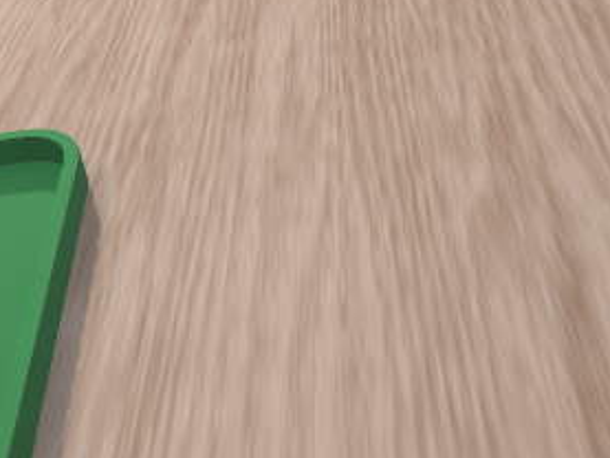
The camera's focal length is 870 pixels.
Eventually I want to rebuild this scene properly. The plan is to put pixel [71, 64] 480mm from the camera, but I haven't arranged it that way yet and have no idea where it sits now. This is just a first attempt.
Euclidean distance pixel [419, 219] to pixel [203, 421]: 108mm
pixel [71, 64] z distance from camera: 434mm
